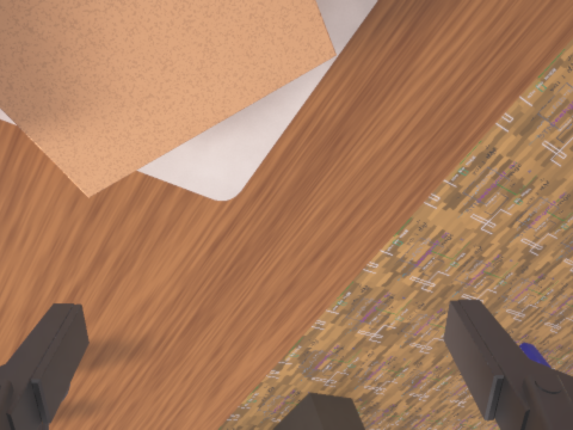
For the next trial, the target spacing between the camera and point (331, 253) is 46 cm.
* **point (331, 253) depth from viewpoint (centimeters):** 44.4
